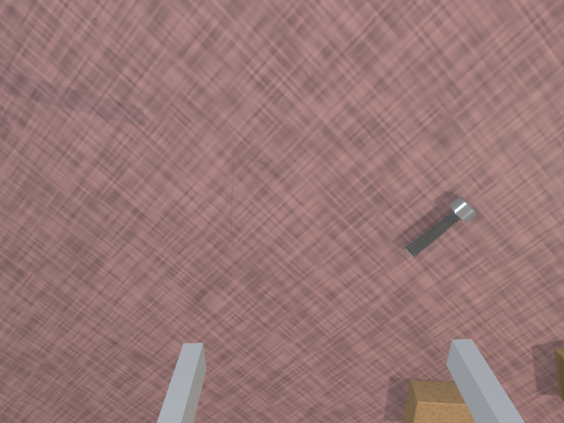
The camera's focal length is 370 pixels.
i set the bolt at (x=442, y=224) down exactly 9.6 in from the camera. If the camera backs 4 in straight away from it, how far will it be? That would be 13.6 in.
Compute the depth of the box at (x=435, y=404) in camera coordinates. 11.3 in from the camera.
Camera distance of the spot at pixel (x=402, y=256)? 10.5 in from the camera.
